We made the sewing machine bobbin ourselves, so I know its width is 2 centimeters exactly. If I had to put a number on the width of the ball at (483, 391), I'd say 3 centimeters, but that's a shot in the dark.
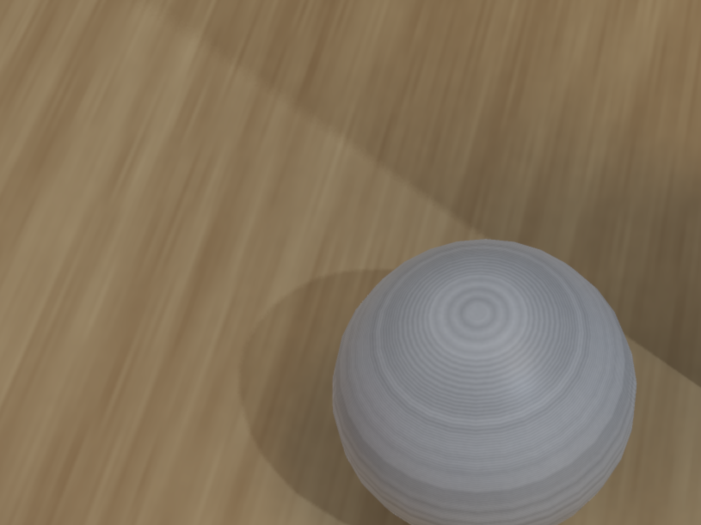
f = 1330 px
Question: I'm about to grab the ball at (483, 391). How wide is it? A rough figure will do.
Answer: approx. 5 centimeters

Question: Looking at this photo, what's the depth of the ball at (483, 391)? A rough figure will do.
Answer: approx. 22 centimeters

